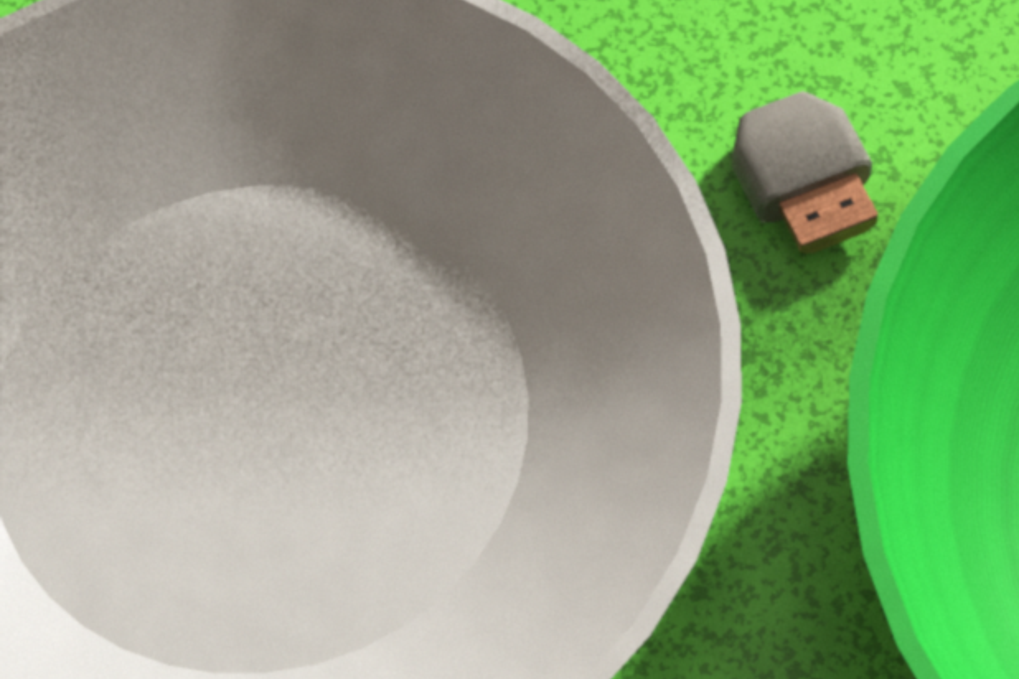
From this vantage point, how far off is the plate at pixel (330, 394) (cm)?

42.6

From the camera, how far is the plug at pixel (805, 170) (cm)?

43.8

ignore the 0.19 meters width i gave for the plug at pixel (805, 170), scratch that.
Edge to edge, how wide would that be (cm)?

2.1

